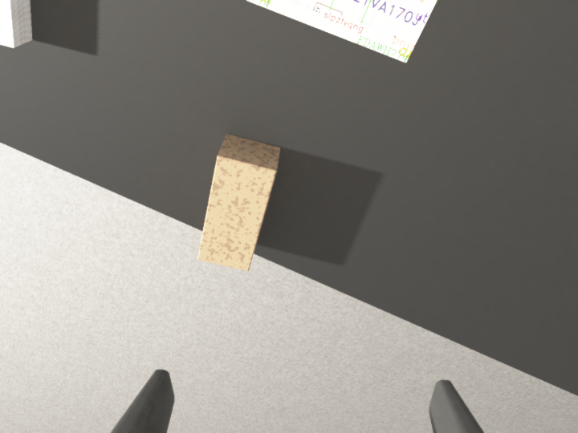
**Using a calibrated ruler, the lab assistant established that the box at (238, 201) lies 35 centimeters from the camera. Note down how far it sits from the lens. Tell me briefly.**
It's 35 centimeters.

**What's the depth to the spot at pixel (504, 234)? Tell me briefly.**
It's 41 centimeters away.

